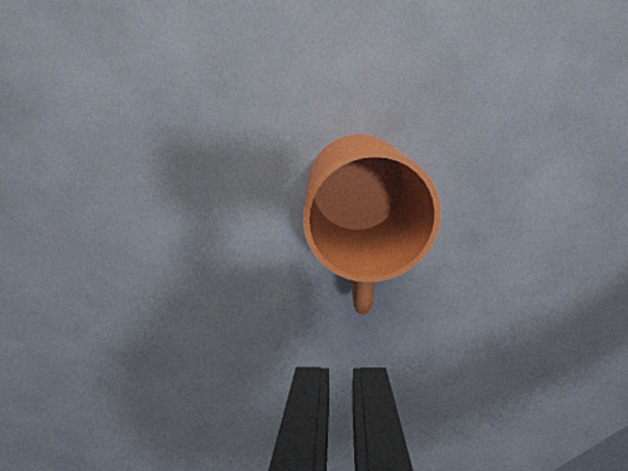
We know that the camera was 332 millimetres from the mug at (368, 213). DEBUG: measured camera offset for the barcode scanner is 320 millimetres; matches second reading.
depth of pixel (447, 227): 341 millimetres
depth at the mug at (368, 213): 332 millimetres
